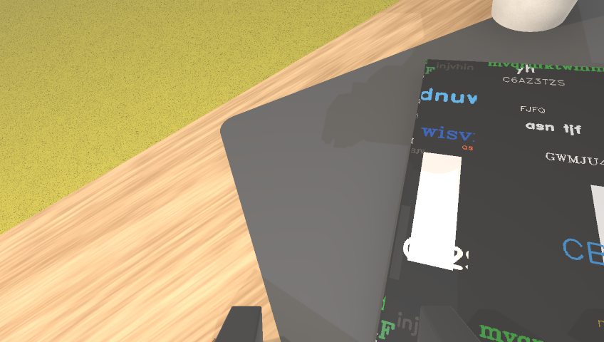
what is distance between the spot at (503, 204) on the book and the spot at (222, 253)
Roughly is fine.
roughly 6 inches
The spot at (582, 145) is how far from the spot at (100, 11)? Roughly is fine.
About 109 inches.
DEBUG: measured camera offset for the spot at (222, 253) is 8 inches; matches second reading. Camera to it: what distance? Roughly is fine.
8 inches from the camera.
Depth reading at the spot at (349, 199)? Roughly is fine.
That's 8 inches.
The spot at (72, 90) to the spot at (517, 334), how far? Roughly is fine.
I get 82 inches.
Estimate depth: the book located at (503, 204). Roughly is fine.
The depth is 7 inches.
